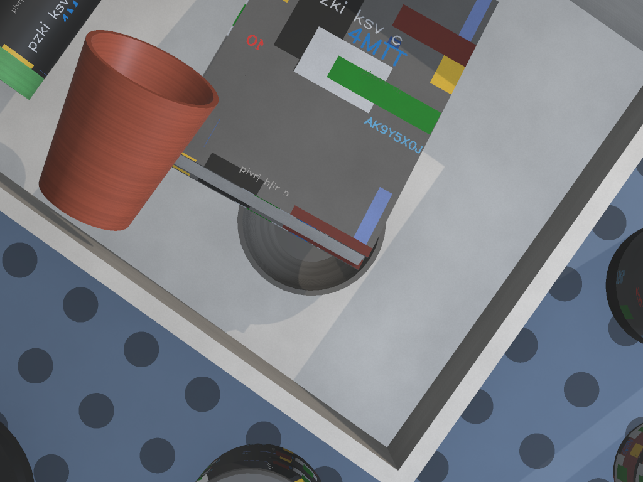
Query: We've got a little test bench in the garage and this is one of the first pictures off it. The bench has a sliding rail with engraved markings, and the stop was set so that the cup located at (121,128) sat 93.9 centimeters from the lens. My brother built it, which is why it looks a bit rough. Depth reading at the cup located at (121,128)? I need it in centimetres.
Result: 93.9 centimeters
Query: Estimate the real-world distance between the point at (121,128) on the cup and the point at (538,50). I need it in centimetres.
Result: approx. 29.1 centimeters
